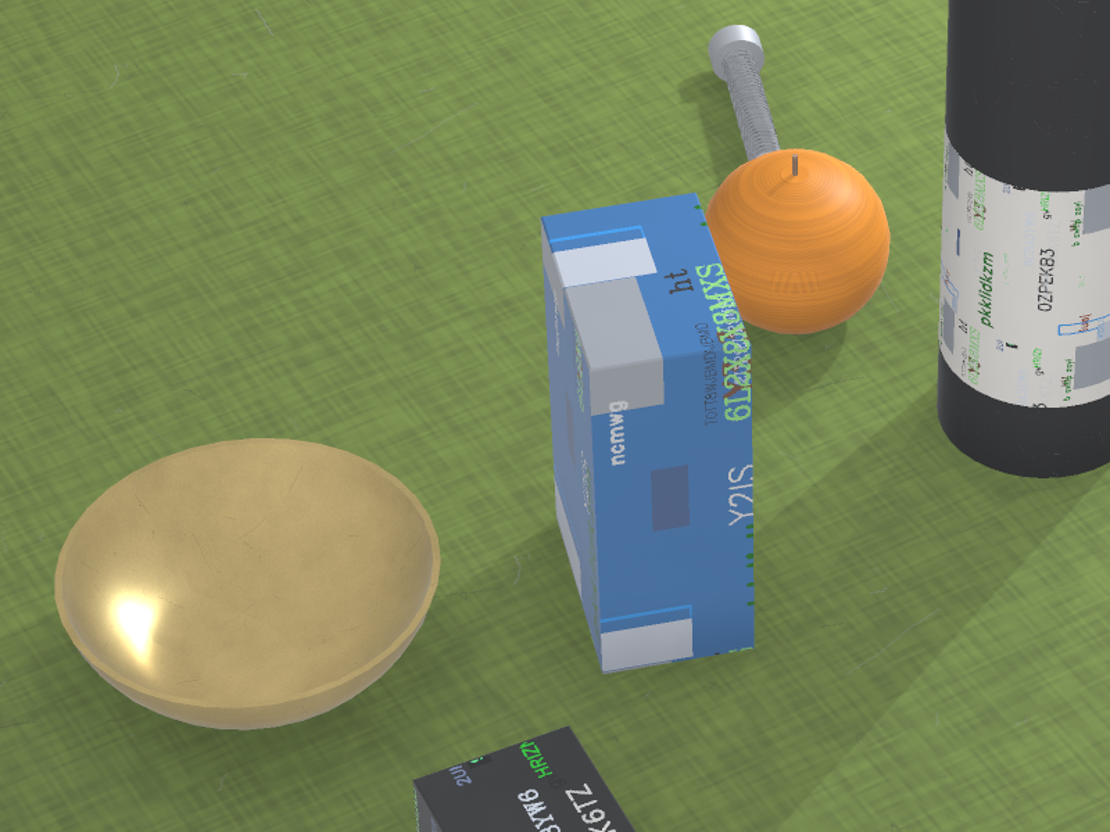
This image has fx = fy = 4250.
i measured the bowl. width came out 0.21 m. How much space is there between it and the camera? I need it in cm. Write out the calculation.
Real span = 21.0 cm, as given
Endpoints: (54, 583), (437, 583)
Apparent span = 437 − 54 = 383 px
Depth = focal length × real span / apparent span = 4250 × 21.0 / 383 = 233.0 cm
